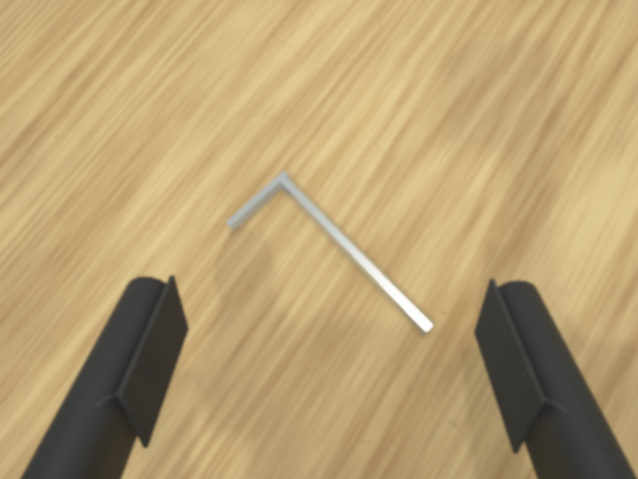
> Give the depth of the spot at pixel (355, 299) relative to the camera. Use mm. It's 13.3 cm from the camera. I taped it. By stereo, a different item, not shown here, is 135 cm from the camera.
133 millimeters
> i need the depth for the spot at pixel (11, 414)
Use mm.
146 millimeters
